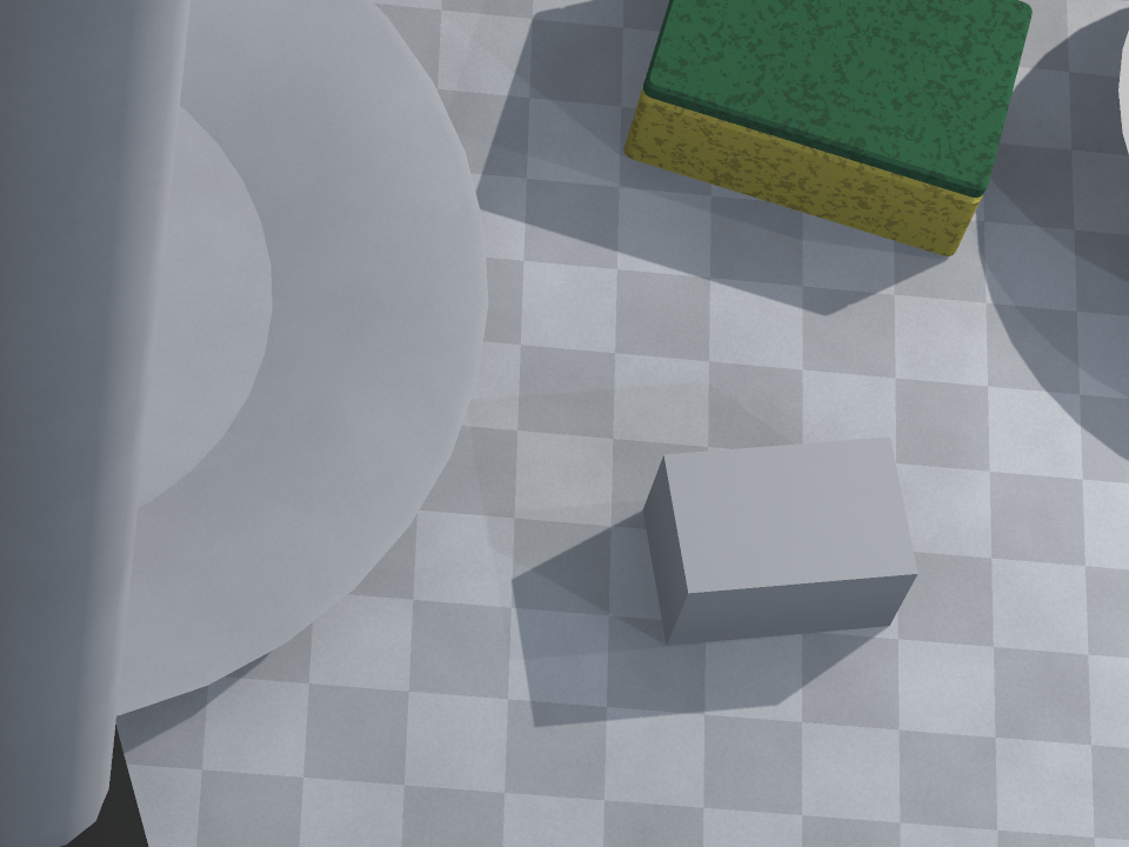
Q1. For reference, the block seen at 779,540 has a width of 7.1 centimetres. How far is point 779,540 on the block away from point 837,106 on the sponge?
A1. About 13.4 centimetres

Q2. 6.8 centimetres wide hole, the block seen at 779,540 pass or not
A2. No

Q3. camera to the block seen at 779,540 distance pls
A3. About 108 centimetres

